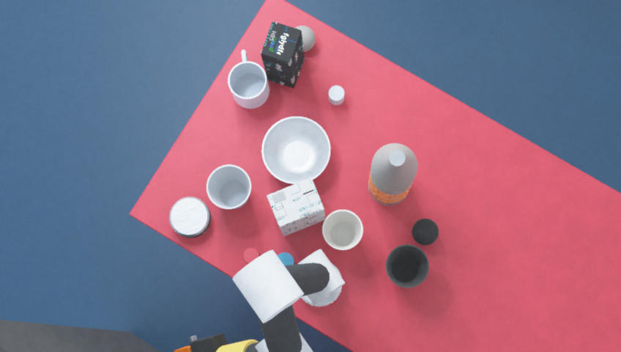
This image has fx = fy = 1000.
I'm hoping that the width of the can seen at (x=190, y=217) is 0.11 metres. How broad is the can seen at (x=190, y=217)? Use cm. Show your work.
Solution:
Depth ≈ 210.9 cm
Edges: (175, 231), (204, 203)
Apparent span = √((204 − 175)² + (231 − 203)²) = 40 px
Actual span = depth × apparent span ÷ focal length = 210.9 × 40 ÷ 1000 = 8.4 cm
